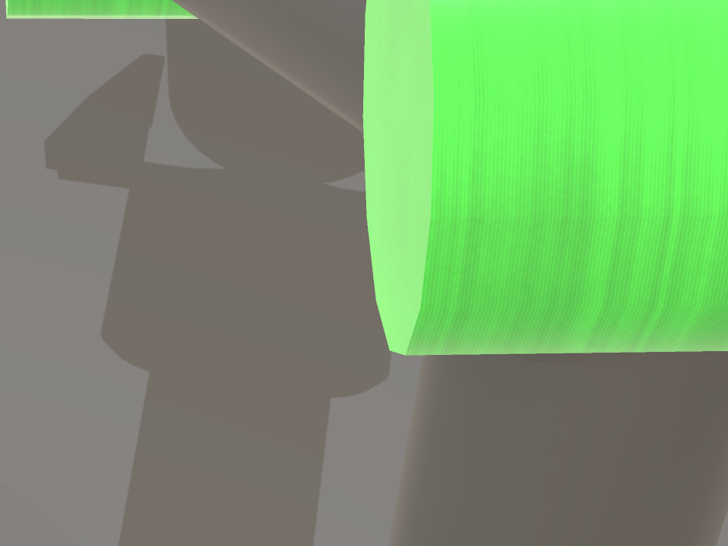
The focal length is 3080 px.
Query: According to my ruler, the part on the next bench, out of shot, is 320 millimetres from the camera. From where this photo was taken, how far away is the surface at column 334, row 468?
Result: Roughly 919 millimetres
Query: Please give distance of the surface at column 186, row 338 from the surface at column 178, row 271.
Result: Roughly 26 millimetres
